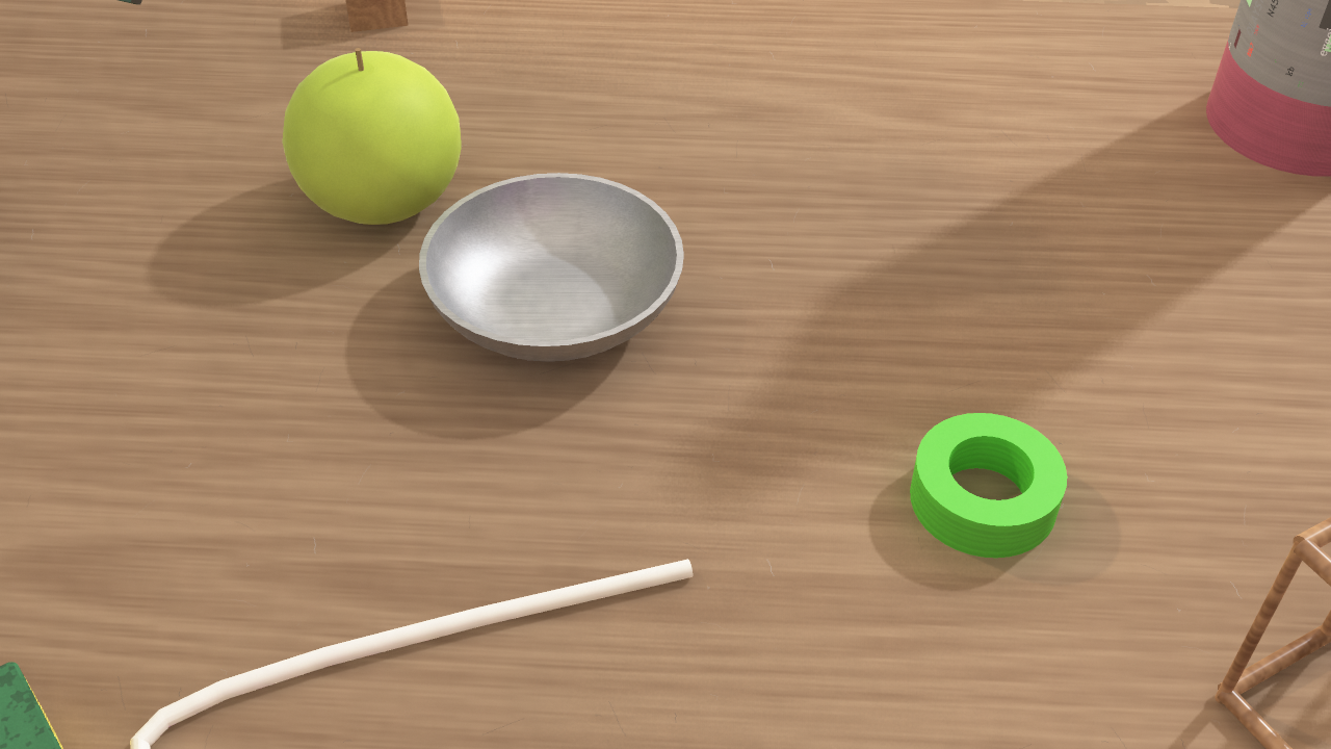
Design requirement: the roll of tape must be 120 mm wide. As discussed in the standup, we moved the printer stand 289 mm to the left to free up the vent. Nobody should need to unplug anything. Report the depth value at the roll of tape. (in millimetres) 525
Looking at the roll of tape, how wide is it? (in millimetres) 54
